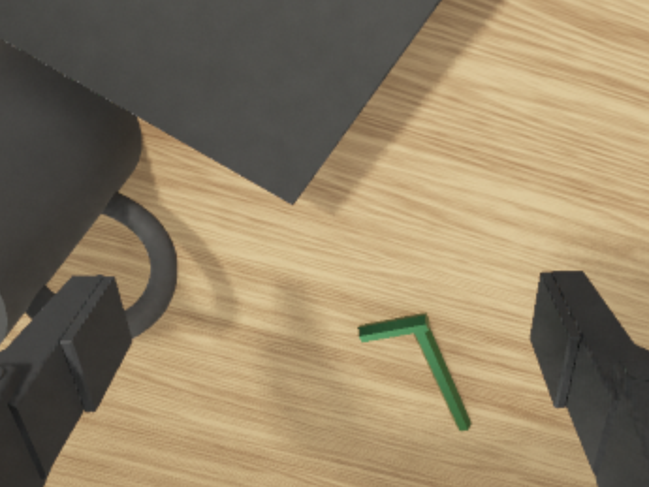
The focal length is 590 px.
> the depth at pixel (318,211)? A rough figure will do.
about 0.25 meters
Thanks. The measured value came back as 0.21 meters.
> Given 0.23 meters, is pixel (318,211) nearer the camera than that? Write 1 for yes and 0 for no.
1
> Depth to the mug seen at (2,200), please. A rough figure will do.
about 0.14 meters
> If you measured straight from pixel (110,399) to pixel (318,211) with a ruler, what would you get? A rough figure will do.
about 0.17 meters
